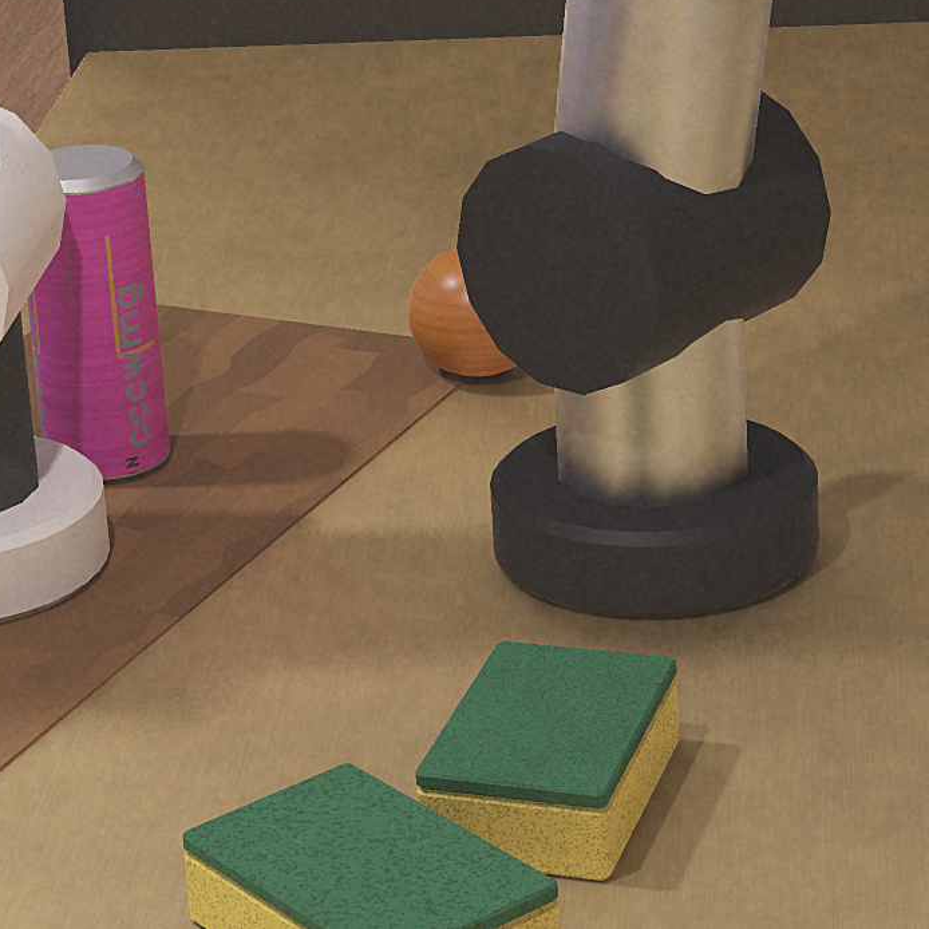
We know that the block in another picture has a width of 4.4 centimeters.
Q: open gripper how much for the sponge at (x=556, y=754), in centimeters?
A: 6.9
